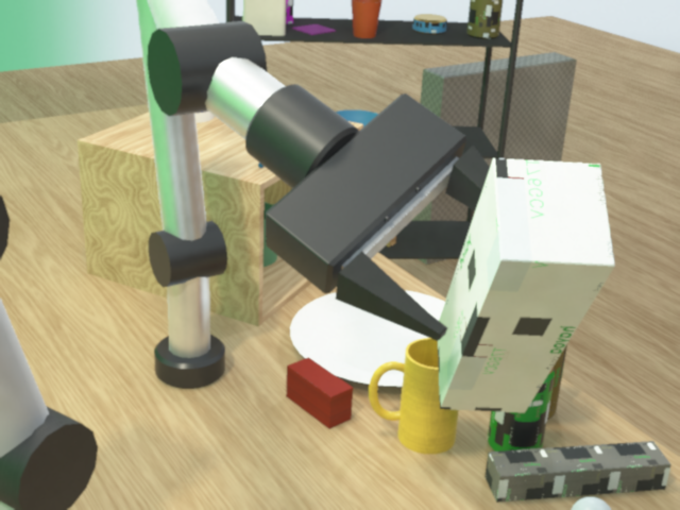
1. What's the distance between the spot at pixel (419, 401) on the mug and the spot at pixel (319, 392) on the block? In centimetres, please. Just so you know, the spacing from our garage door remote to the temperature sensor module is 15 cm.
12.2 cm
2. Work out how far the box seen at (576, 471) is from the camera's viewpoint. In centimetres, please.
100.6 cm
